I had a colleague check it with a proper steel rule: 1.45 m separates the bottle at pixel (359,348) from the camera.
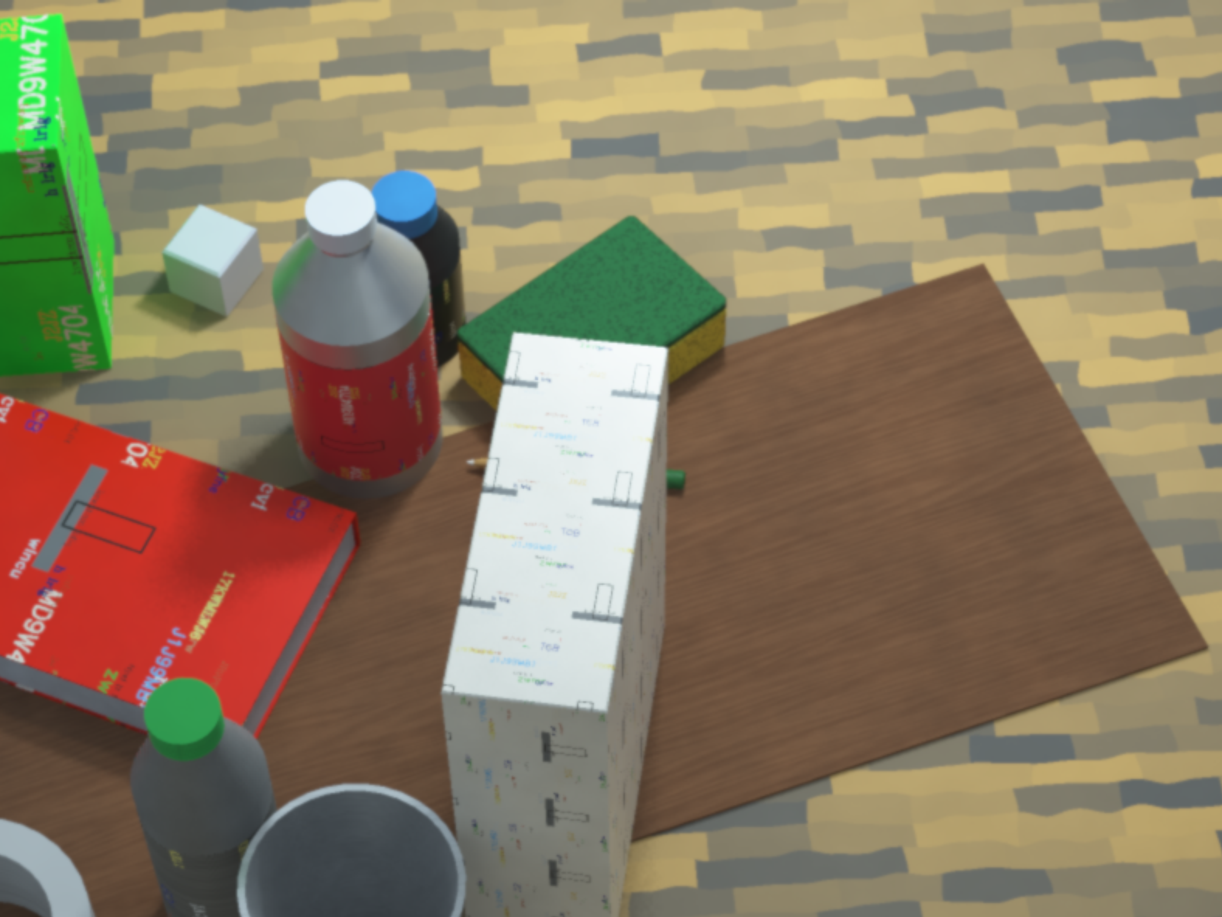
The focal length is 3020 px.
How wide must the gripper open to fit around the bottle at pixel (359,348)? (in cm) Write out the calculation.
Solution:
Distance ≈ 145.0 cm, as given
Opposite edges: (281, 351), (431, 327)
Size in the image = √((431 − 281)² + (351 − 327)²) = 152 px
True size = distance × size in the image ÷ focal length = 145.0 × 152 ÷ 3020 = 7.3 cm
